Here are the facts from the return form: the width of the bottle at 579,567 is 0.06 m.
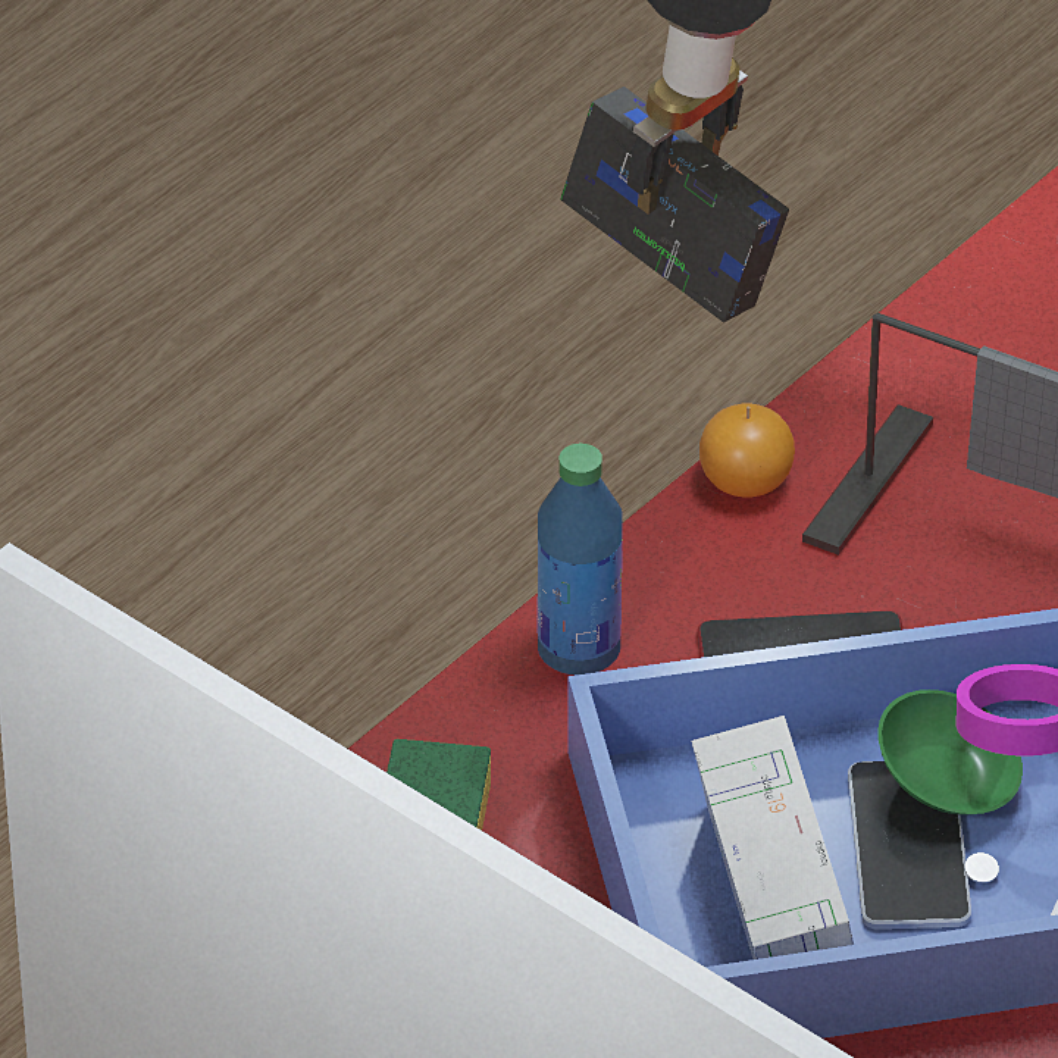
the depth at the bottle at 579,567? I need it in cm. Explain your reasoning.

Actual size = 6.0 cm (your figure)
Endpoints: (538, 559), (620, 559)
Size in the image = 620 - 538 = 82 px
Focal length ≈ 6350 px
Depth = focal length × actual size / size in the image = 6350 × 6.0 / 82 = 464.6 cm
